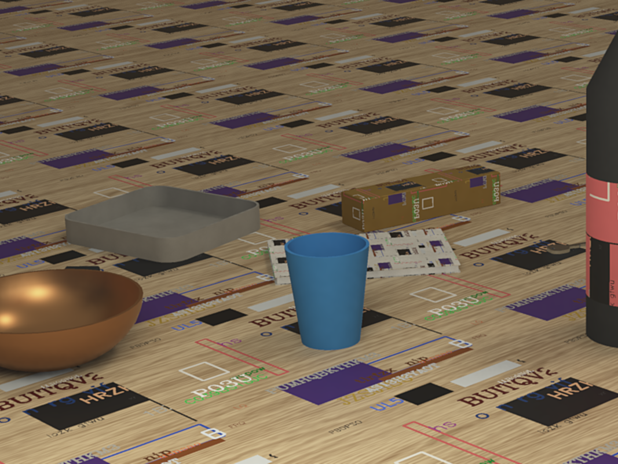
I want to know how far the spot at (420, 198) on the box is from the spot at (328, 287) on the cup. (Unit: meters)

~0.43 m

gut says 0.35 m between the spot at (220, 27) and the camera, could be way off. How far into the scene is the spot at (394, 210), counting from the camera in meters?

~1.99 m

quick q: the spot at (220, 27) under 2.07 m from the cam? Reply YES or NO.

NO

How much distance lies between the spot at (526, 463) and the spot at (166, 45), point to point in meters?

~1.87 m

